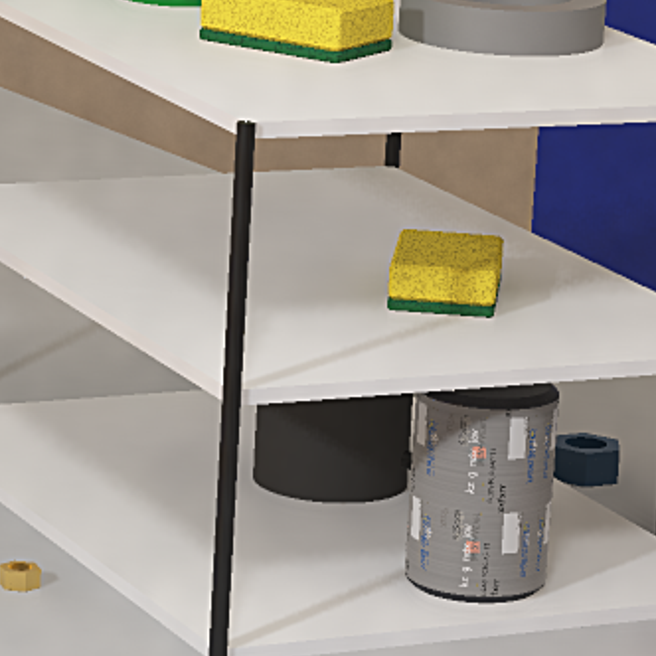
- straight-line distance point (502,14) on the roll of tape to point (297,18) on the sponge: 0.11 m
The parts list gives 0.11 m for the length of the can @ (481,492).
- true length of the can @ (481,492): 0.11 m
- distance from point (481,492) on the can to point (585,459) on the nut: 0.26 m
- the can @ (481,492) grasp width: 0.07 m
